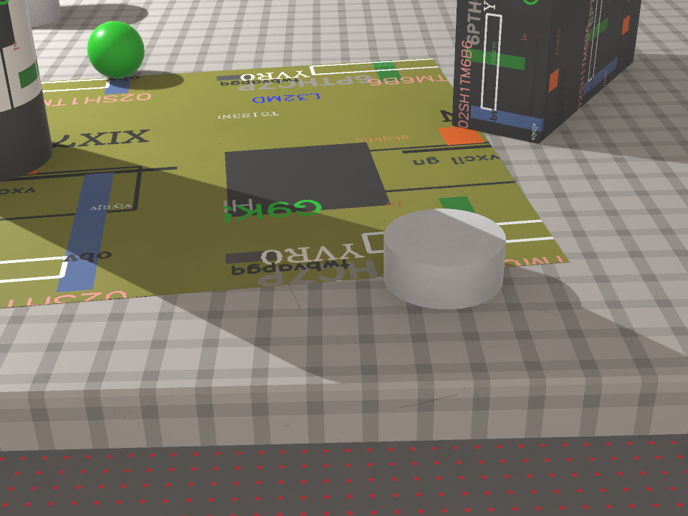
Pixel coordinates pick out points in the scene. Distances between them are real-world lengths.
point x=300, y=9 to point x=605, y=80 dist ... 300 millimeters.
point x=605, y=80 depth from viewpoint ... 657 millimeters.
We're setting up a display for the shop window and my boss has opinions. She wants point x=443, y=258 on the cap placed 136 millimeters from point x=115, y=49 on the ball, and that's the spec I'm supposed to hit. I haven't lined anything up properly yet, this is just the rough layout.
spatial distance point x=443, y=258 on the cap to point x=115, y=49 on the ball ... 352 millimeters.
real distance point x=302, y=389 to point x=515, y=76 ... 272 millimeters.
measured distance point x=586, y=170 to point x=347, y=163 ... 134 millimeters.
